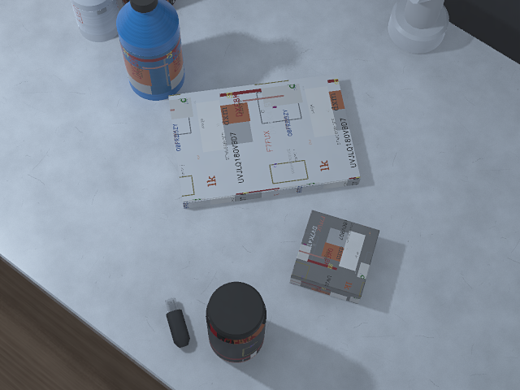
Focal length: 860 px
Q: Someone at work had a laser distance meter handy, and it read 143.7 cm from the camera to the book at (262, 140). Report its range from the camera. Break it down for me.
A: Distance from the camera = 143.7 cm (from the question)
So the depth is 143.7 cm.
